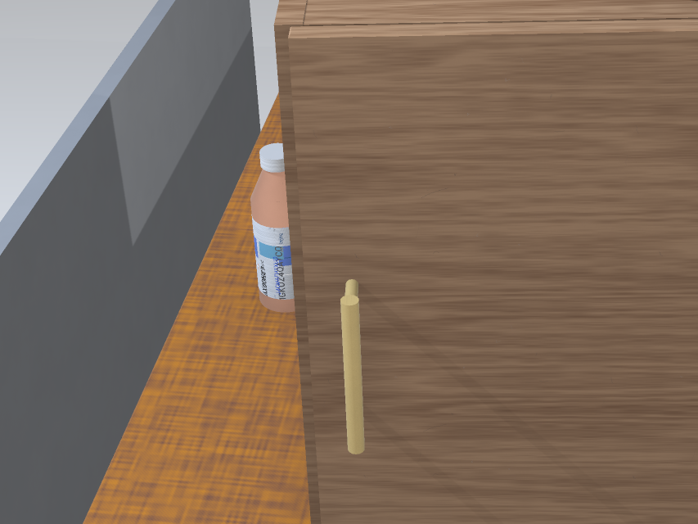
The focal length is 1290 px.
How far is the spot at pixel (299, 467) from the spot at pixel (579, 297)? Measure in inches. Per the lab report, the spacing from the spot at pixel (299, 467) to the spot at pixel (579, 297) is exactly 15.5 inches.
15.5
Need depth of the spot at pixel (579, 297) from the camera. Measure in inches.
36.1
